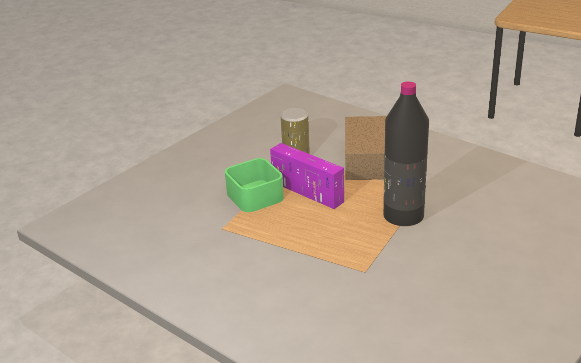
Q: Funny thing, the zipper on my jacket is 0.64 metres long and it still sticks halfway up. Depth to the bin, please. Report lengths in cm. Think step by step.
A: Real span ≈ 13.1 cm
Opposite edges: (226, 193), (281, 176)
Span in the image = √((281 - 226)² + (193 - 176)²) = 58 px
Focal length ≈ 810 px
Distance = focal length · real span / span in the image = 810 · 13.1 / 58 = 182.9 cm
